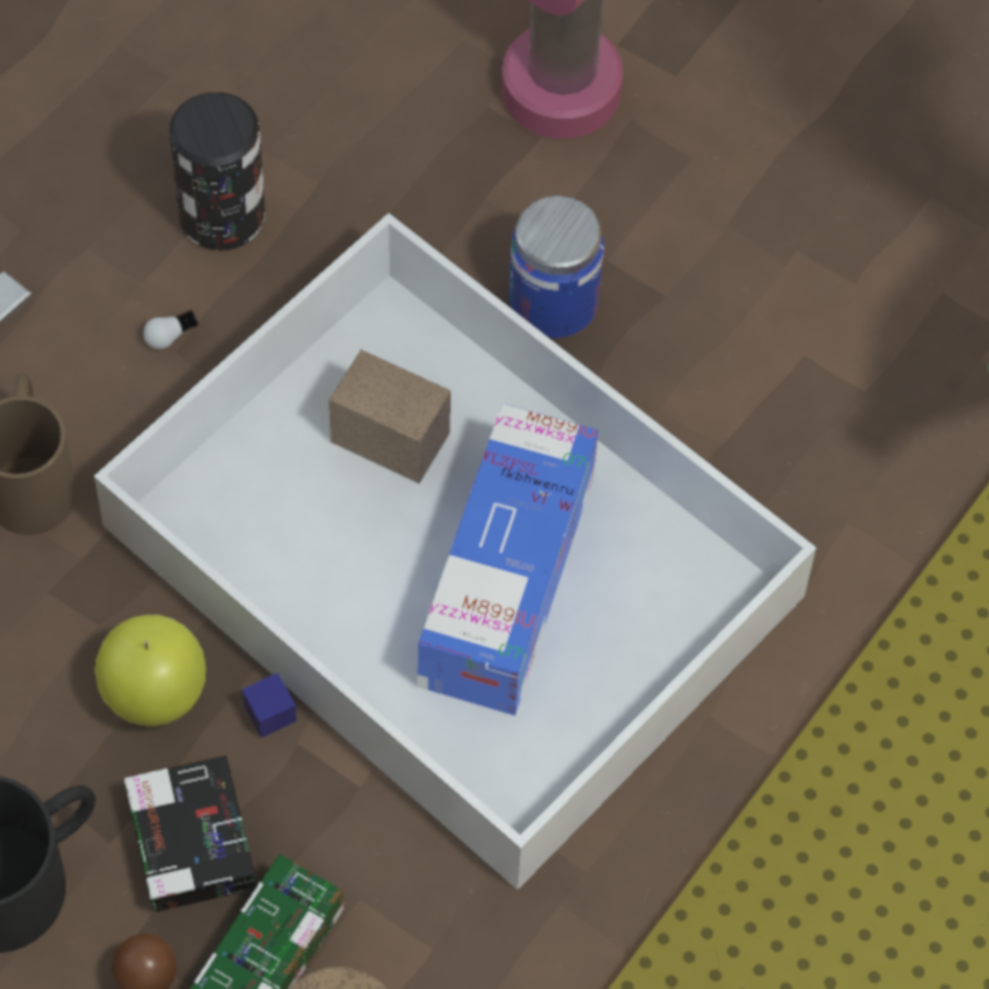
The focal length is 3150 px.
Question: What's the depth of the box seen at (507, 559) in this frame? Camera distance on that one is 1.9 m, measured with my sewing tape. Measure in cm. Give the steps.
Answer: Depth = 190.0 cm (your figure)
There's nothing to calculate: the depth is 190.0 cm.
